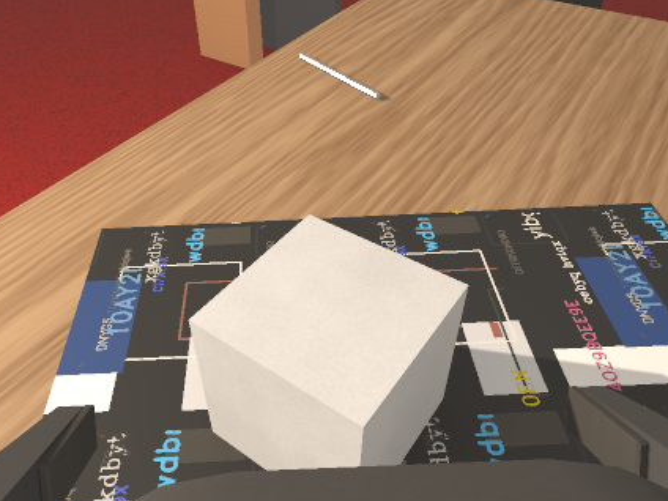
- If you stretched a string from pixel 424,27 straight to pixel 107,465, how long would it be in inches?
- about 13.2 inches
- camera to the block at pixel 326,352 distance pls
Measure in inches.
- about 5.1 inches
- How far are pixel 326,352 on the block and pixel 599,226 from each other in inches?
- about 5.9 inches
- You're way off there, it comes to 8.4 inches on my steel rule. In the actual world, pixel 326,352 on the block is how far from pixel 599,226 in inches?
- 8.4 inches
